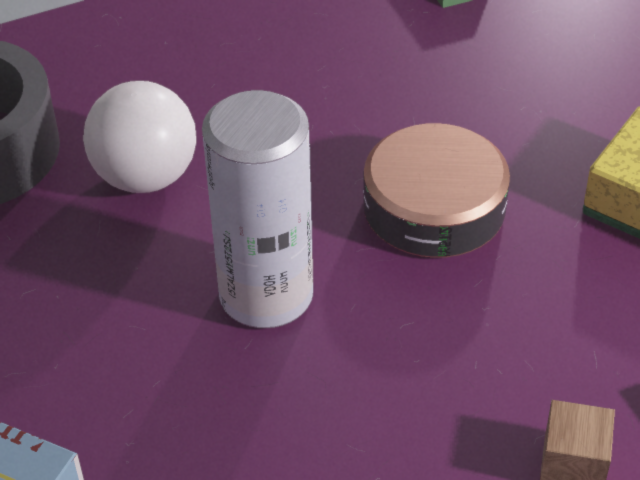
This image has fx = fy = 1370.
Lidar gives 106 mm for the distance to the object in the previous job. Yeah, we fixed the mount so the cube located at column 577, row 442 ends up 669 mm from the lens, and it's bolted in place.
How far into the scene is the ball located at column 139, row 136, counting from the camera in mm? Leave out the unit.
788
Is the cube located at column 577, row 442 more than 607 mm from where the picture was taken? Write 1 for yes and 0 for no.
1
